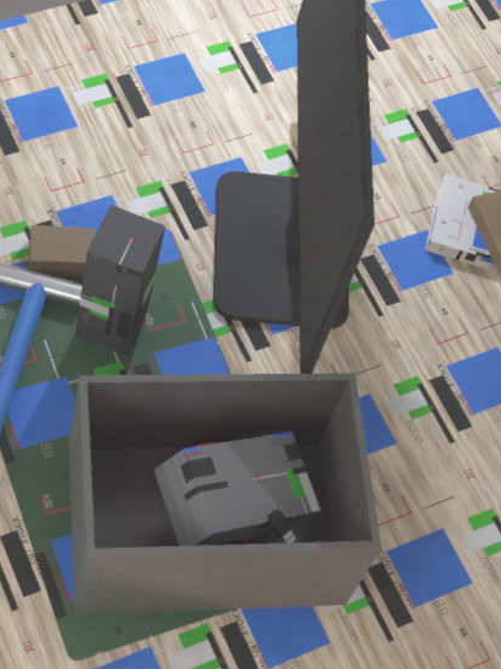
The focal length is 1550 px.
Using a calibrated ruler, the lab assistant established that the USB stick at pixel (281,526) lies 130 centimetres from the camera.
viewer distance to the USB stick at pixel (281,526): 130 centimetres
